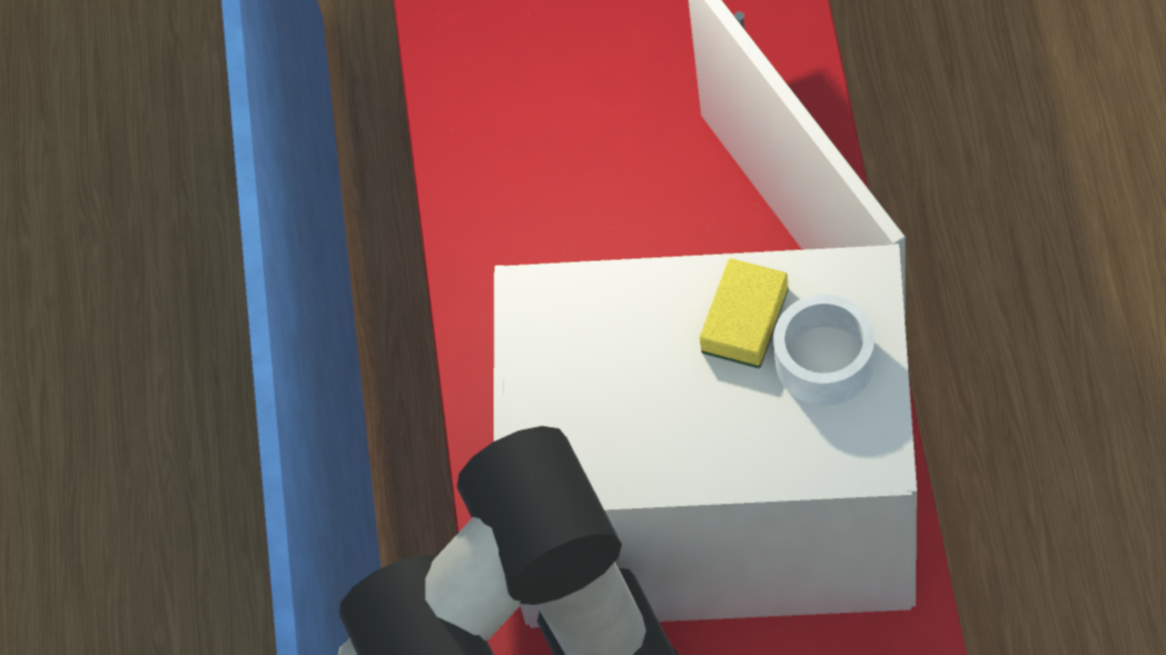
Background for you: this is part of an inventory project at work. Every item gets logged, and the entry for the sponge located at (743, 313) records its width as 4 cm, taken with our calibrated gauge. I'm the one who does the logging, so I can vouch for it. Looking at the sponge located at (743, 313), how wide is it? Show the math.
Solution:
Actual size = 4.0 cm (given)
So the width is 4.0 cm.
